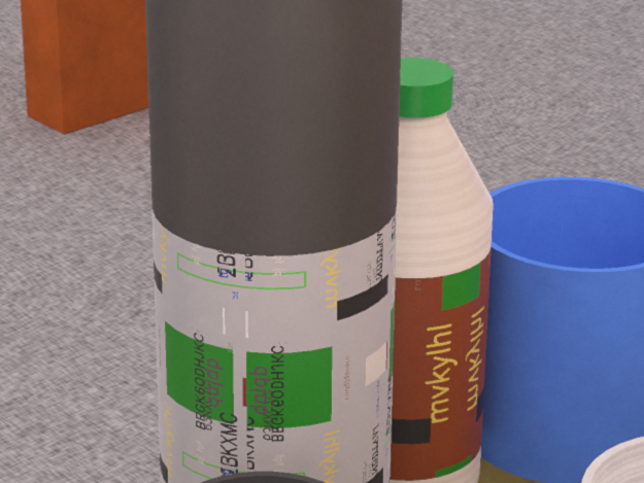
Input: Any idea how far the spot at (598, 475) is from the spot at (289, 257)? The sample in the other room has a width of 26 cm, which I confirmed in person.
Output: about 13.5 cm
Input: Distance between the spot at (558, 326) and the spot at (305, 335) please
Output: about 15 cm
